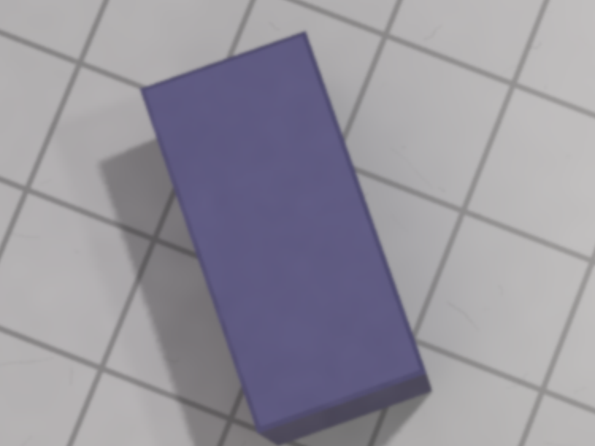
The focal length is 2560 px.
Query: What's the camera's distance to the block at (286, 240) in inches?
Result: 25.2
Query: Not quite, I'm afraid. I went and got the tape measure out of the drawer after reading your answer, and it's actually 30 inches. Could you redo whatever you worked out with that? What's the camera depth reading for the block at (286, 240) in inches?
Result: 30
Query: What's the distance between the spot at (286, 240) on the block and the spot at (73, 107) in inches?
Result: 4.8
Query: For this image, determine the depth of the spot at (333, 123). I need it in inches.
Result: 30.2
